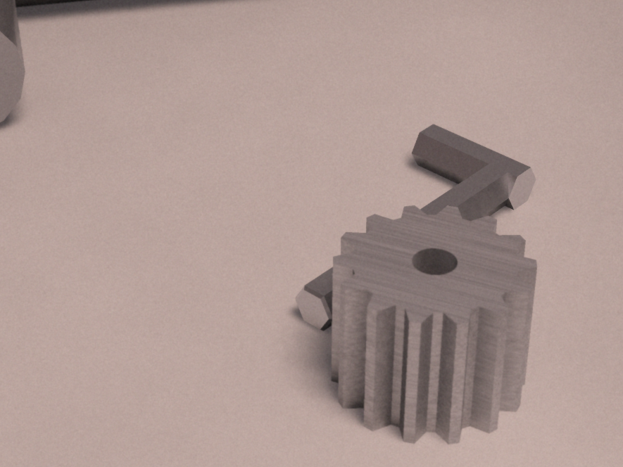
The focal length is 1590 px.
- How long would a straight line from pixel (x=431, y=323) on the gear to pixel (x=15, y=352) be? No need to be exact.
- Approximately 7 cm
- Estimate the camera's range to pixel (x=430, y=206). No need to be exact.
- Approximately 28 cm
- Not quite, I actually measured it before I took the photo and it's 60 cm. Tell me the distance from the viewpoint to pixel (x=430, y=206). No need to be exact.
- 60 cm
